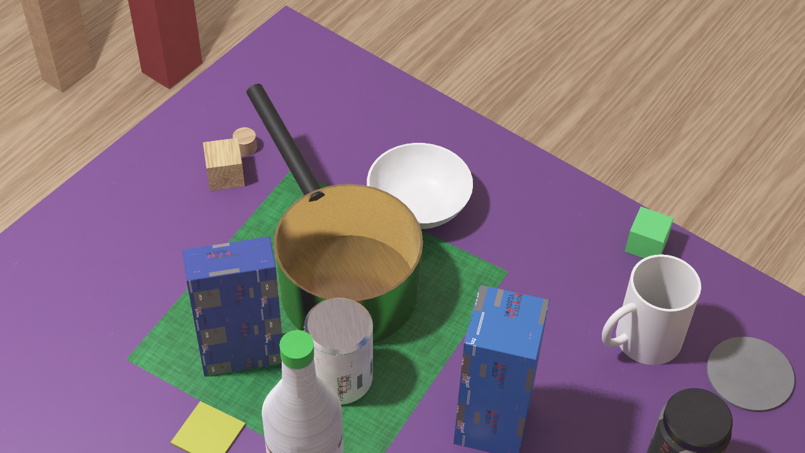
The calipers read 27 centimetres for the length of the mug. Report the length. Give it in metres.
0.27 m

